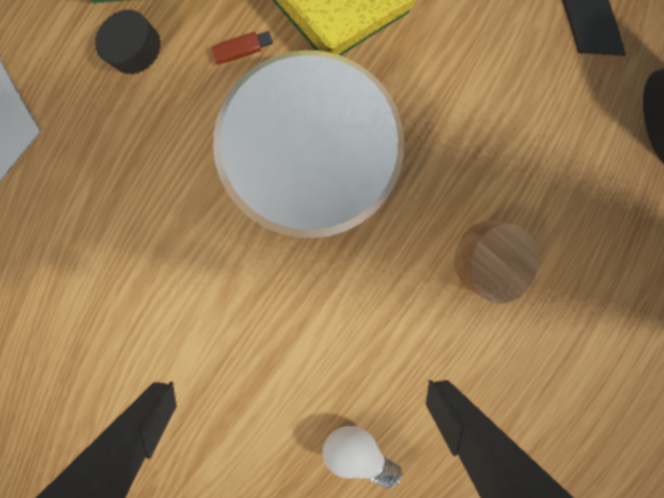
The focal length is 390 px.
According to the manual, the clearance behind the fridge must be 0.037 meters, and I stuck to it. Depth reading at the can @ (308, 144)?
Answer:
about 0.163 meters
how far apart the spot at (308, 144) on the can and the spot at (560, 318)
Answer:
about 0.193 meters
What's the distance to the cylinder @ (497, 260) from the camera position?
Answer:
about 0.191 meters
